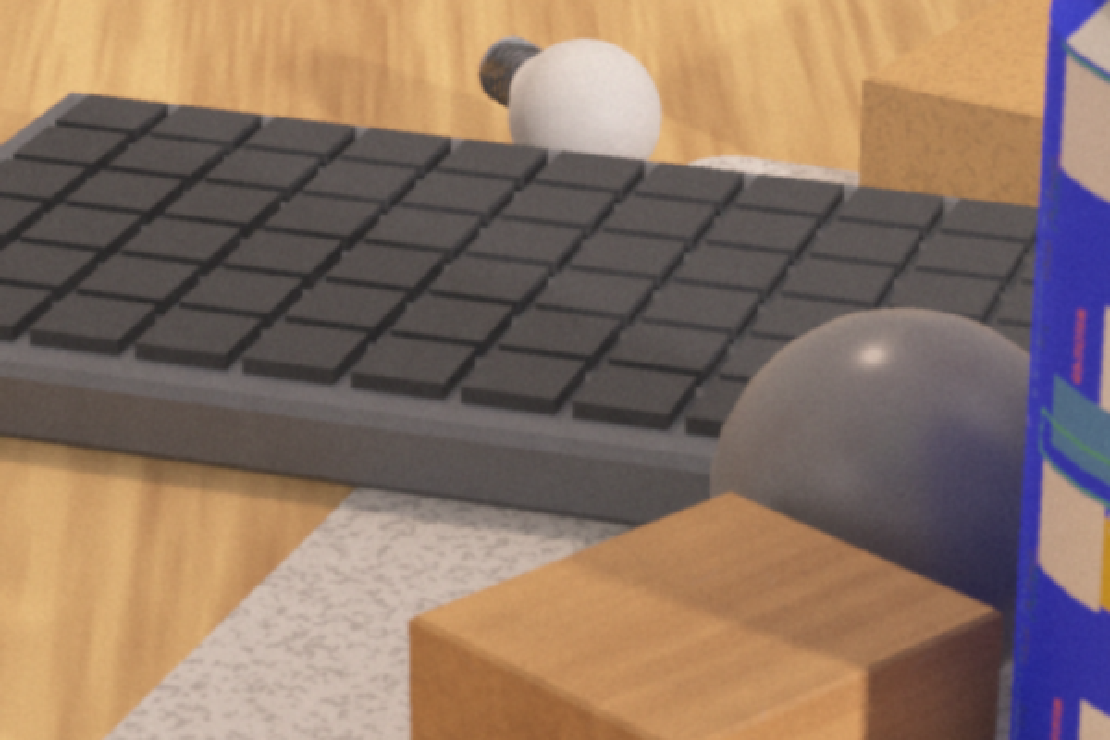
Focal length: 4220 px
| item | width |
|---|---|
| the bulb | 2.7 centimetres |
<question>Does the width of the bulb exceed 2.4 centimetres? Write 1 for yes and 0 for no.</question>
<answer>1</answer>
